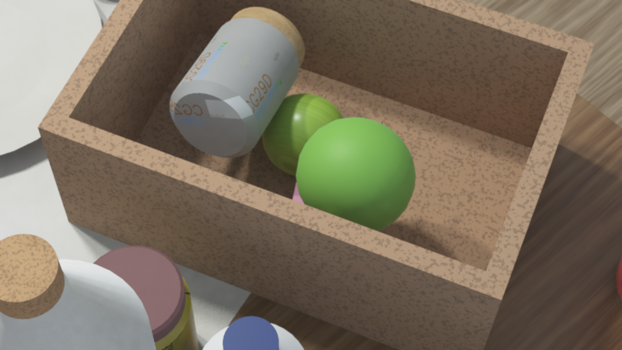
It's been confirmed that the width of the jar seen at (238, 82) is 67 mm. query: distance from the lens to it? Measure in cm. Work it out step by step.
Physical size ≈ 6.7 cm (from the question)
Opposite edges: (201, 54), (277, 109)
Apparent size = √((277 − 201)² + (109 − 54)²) = 94 px
Focal length ≈ 1170 px
Depth = focal length × physical size / apparent size = 1170 × 6.7 / 94 = 83.4 cm
